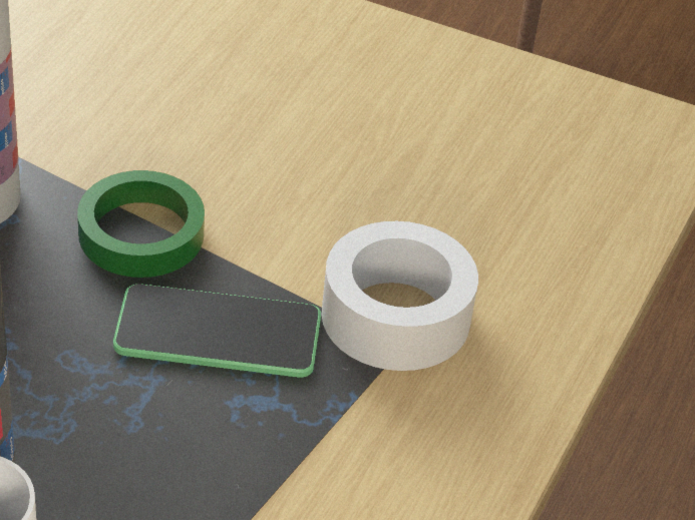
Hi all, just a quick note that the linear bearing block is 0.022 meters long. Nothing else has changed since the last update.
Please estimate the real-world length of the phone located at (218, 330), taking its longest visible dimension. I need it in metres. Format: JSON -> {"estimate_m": 0.15}
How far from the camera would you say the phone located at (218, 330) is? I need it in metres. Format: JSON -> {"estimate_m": 1.4}
